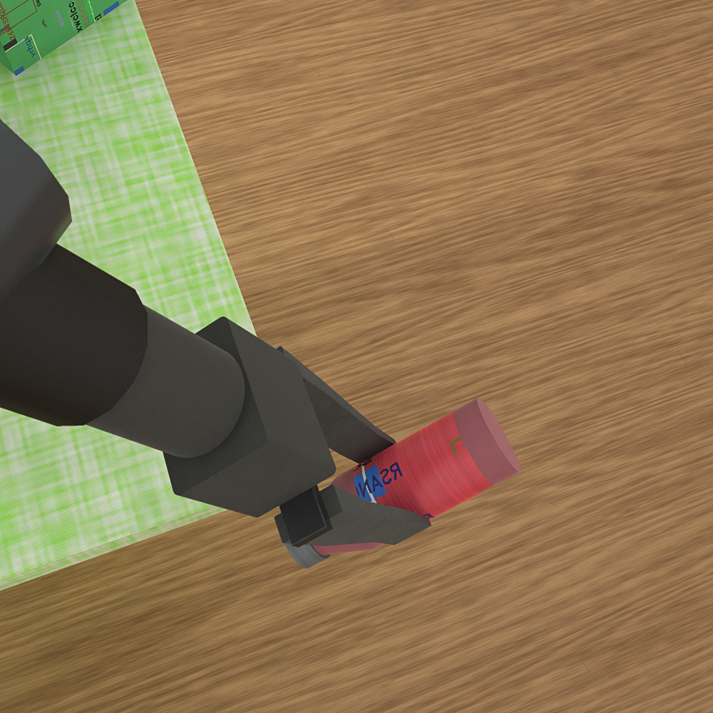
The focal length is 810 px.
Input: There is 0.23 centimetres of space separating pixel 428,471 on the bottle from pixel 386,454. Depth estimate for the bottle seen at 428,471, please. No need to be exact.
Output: 42 centimetres
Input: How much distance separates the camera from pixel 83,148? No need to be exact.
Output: 64 centimetres
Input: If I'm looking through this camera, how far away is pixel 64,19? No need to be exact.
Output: 66 centimetres
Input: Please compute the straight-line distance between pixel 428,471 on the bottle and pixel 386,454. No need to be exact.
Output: It looks closer to 3 centimetres, so I'd double-check that 0.23 centimetres.
